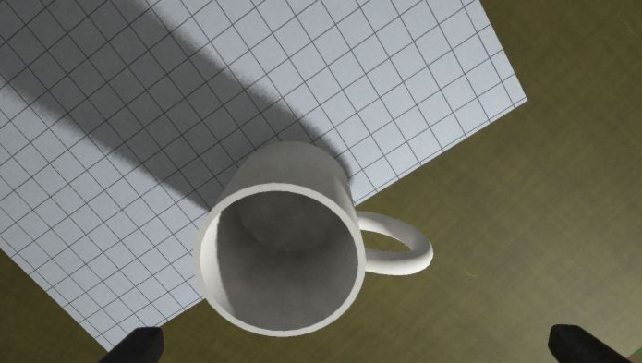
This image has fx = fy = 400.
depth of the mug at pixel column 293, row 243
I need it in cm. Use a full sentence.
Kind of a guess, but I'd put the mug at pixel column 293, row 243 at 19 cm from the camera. Along the camera's viewing axis, the mug at pixel column 293, row 243 is 23.6 centimeters out.
